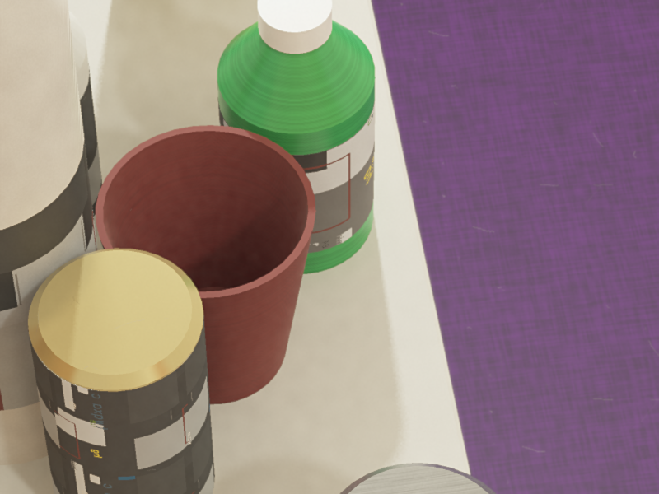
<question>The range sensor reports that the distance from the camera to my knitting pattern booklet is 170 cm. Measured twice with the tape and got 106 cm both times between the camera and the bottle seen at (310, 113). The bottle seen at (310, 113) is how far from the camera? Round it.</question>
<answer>106 cm</answer>
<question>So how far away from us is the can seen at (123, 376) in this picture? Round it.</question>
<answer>96 cm</answer>
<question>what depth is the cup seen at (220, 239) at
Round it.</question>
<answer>111 cm</answer>
